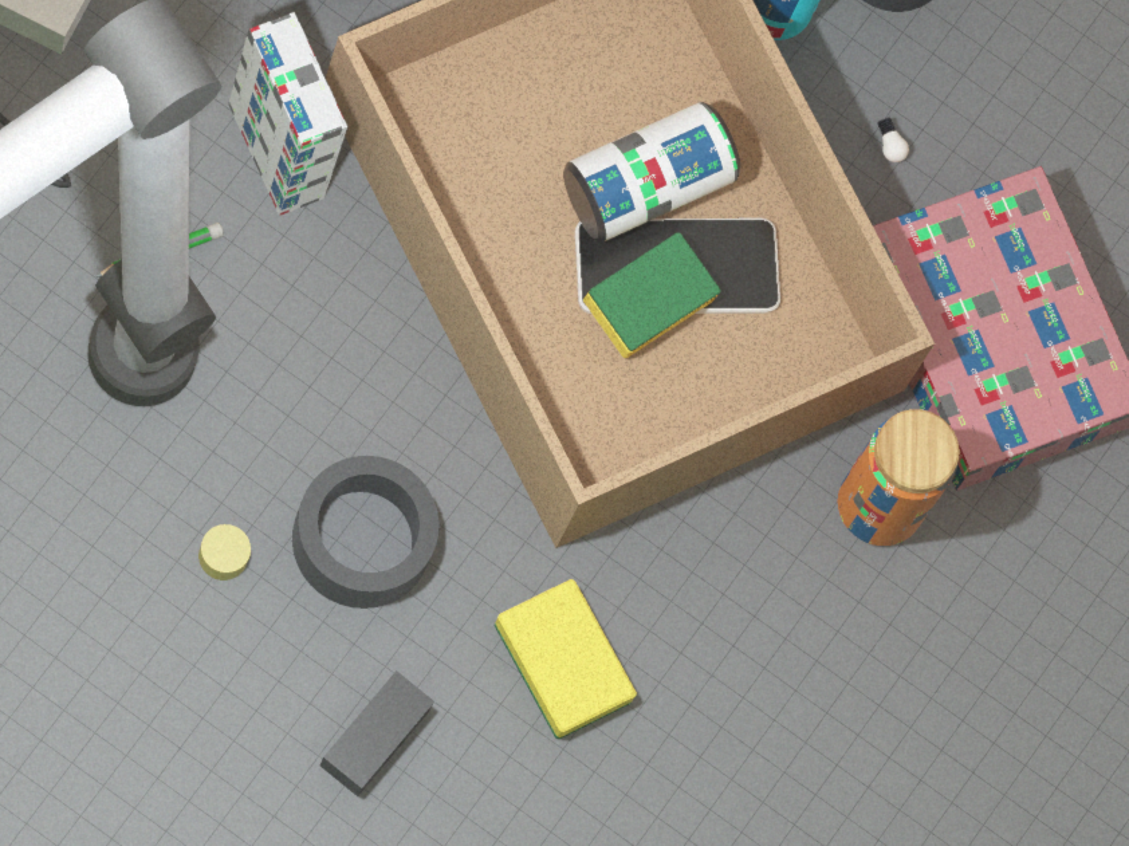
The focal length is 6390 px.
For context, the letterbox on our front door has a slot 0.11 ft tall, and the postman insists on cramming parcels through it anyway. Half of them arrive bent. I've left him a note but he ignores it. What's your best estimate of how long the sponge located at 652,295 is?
0.3 ft

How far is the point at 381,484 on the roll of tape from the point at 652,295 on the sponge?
0.8 ft

